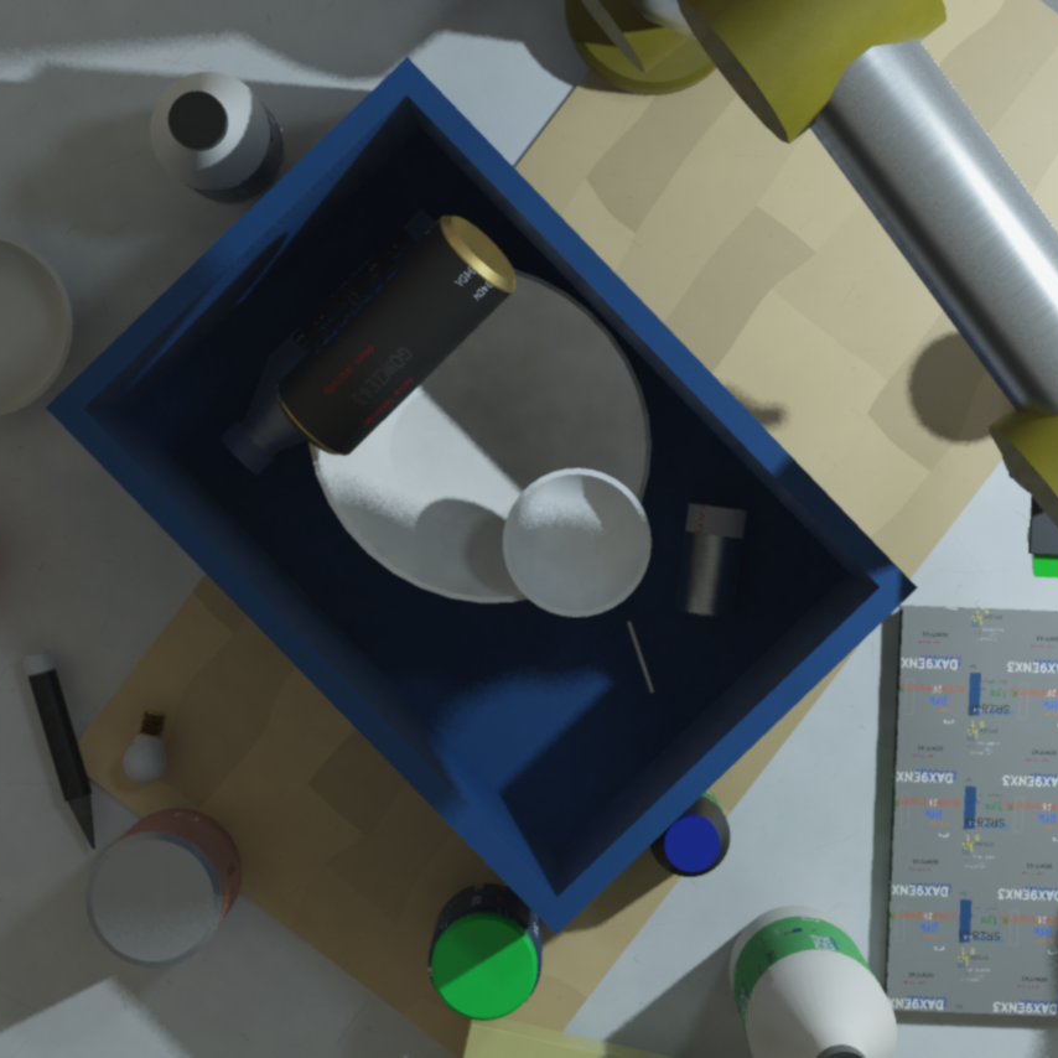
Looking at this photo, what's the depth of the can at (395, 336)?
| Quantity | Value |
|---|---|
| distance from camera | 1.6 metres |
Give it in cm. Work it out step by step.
Depth = 160.0 cm (your figure)
There's nothing to calculate: the depth is 160.0 cm.
